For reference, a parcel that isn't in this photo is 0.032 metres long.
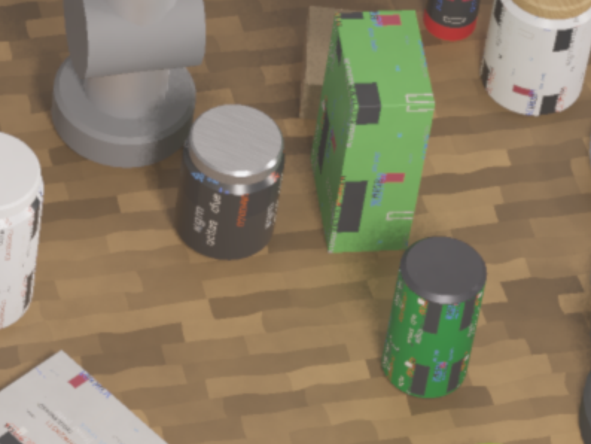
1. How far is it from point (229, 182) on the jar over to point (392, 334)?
0.17 metres
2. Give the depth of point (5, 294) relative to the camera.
3.79 metres
